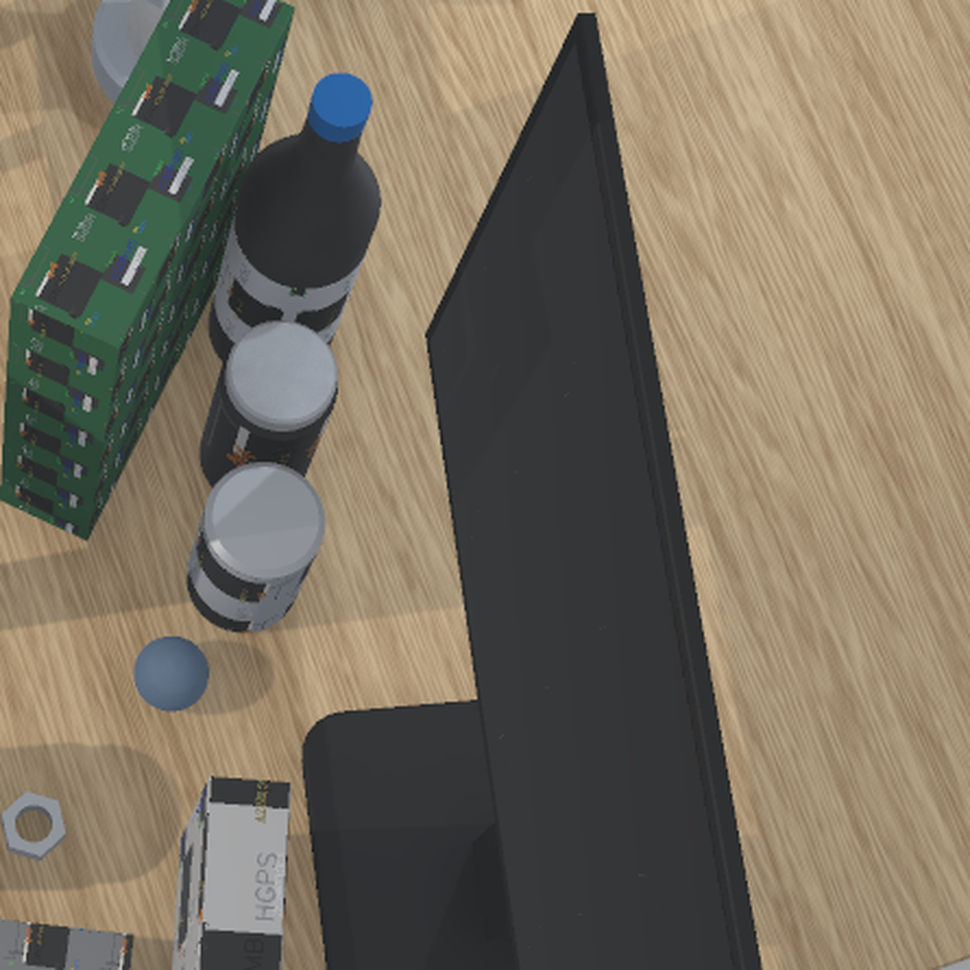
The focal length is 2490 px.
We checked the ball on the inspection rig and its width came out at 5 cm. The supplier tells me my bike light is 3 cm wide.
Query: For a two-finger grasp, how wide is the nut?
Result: 4 cm
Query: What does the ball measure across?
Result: 5 cm
